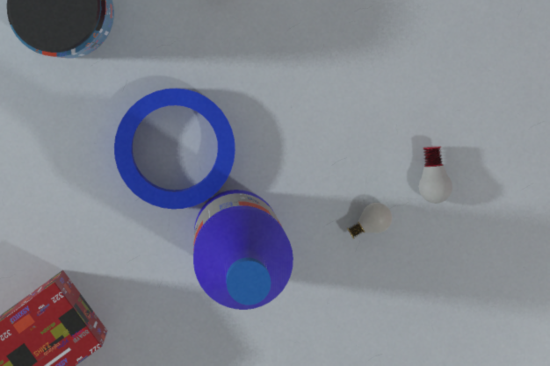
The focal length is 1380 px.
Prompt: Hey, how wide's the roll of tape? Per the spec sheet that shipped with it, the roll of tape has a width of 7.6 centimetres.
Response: 7.6 centimetres.

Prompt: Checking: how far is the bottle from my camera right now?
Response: Around 71.2 centimetres.

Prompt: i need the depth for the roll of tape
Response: Around 87.3 centimetres.

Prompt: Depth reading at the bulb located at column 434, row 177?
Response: Around 87.2 centimetres.

